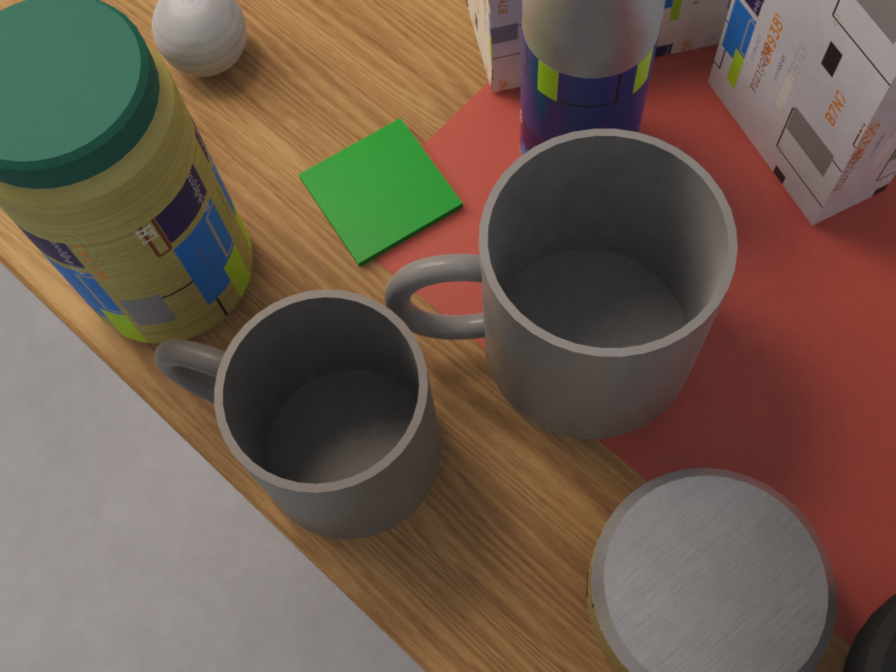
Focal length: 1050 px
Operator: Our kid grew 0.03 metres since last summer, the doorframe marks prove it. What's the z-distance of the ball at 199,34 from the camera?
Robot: 0.468 metres
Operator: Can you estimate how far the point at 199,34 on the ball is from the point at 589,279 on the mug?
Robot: 0.205 metres
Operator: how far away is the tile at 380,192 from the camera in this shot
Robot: 0.469 metres
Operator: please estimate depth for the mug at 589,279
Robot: 0.447 metres
